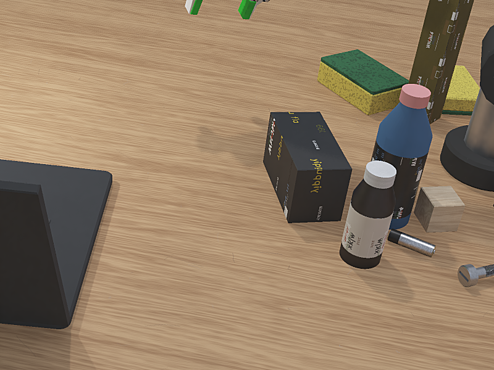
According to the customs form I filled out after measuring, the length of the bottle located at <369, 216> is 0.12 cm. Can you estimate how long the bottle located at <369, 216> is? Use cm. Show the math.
0.12 cm can't be right, so I'll go by the picture.
Depth ≈ 82.0 cm
Endpoints: (356, 267), (383, 162)
Size in pixels = √((383 − 356)² + (267 − 162)²) = 108 px
Focal length ≈ 810 px
Physical size = depth × size in pixels / focal length = 82.0 × 108 / 810 = 10.9 cm
